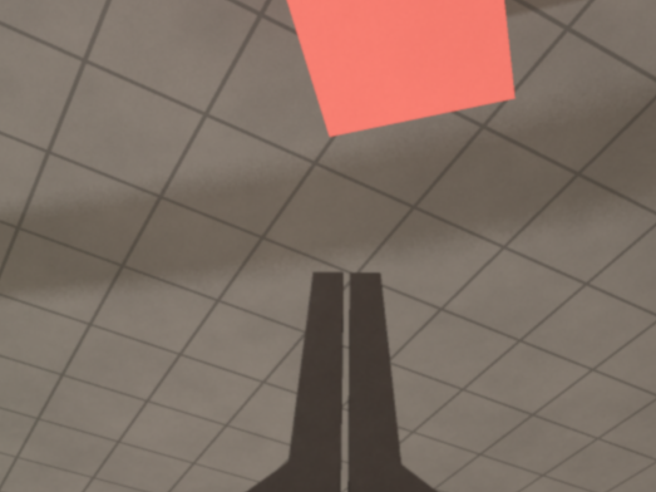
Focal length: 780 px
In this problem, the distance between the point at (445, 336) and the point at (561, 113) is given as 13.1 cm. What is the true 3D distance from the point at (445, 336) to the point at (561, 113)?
13.1 cm.
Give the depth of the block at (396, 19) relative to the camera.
19.5 cm.
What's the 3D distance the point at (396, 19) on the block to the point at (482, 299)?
18.5 cm.
